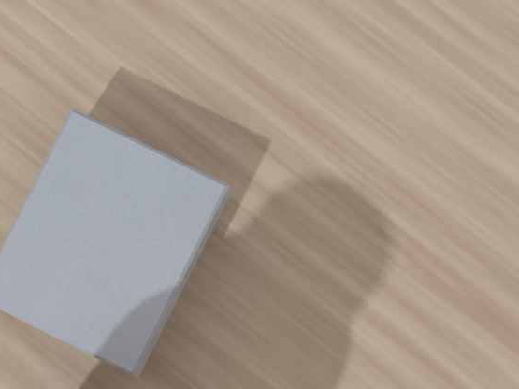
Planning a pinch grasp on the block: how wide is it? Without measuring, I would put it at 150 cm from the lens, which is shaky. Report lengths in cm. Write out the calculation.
Depth ≈ 33.2 cm
Opposite edges: (24, 202), (184, 282)
Size in pixels = √((184 - 24)² + (282 - 202)²) = 179 px
Focal length ≈ 1470 px
Physical size = depth × size in pixels / focal length = 33.2 × 179 / 1470 = 4.0 cm
